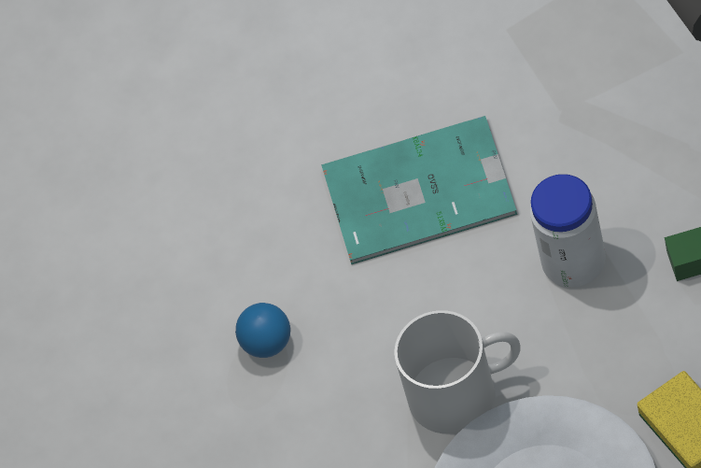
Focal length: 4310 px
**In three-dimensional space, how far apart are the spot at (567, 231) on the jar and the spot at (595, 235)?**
0.04 m

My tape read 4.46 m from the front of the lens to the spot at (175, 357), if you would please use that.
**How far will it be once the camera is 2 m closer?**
2.46 m

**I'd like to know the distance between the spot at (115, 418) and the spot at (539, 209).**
0.49 m

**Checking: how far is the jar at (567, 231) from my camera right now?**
4.34 m

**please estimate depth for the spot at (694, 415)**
4.31 m

